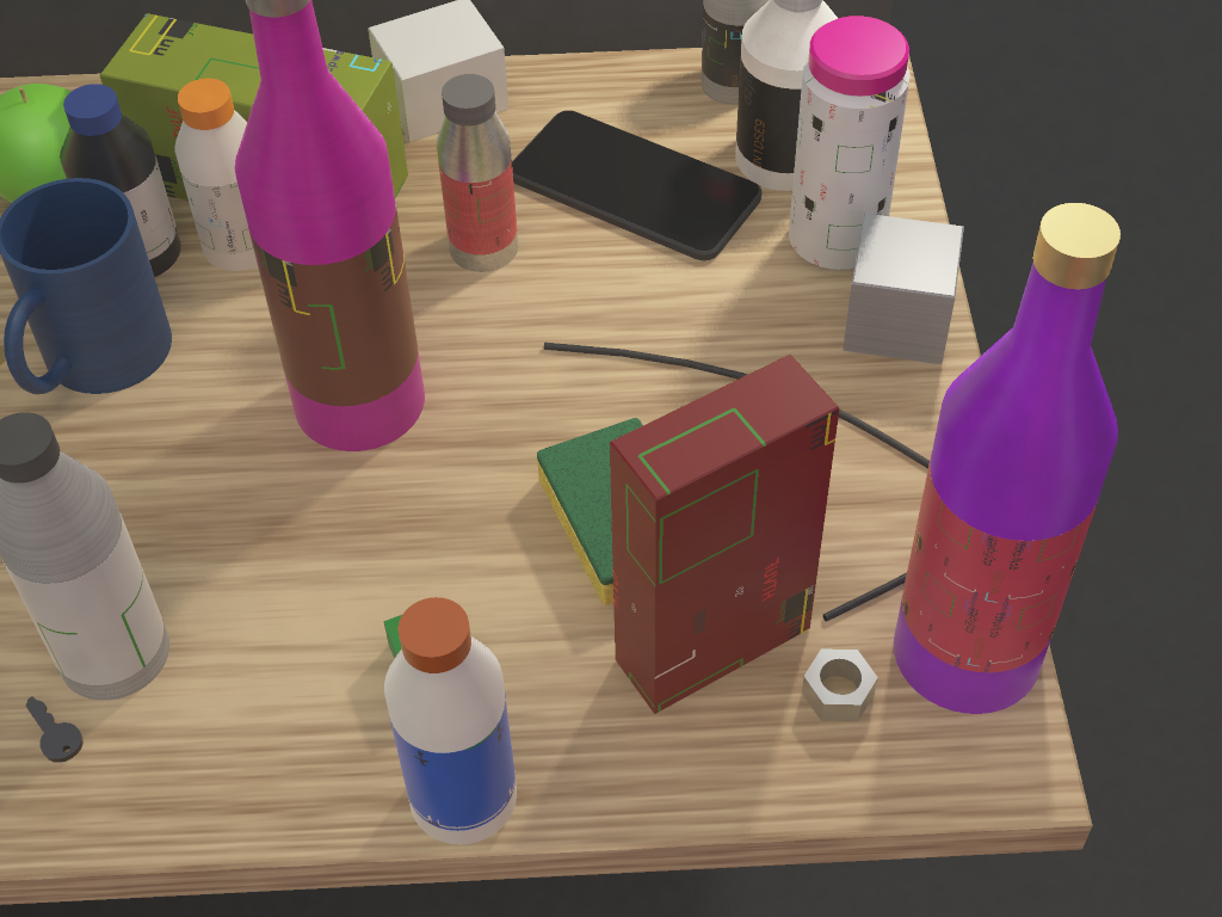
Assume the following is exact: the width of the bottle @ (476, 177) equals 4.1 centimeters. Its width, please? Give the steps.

Physical size = 4.1 cm (given)
So the width is 4.1 cm.
